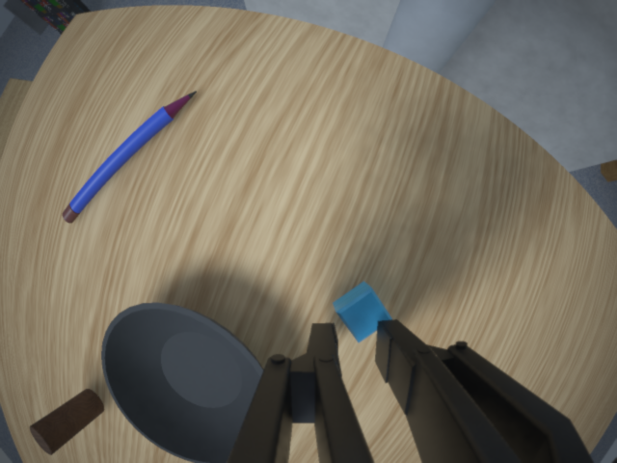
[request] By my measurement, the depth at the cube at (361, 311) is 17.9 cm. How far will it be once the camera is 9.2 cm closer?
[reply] 8.7 cm
